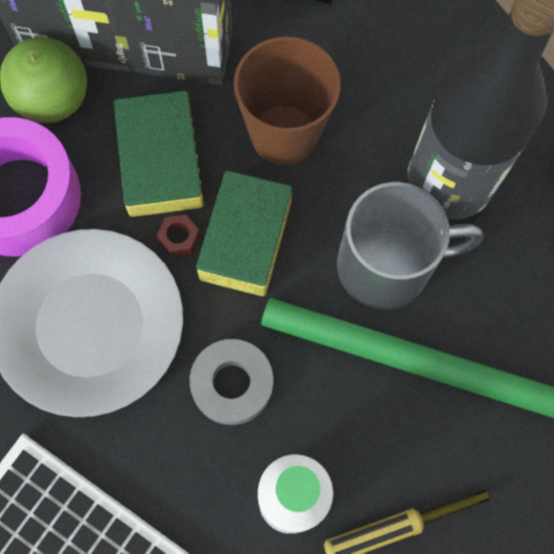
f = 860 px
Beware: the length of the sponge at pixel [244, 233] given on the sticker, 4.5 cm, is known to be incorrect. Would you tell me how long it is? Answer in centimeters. 9.8 cm
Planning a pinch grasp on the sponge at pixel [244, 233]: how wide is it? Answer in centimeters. 6.3 cm
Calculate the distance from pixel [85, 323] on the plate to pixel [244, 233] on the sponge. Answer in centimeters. 15.8 cm
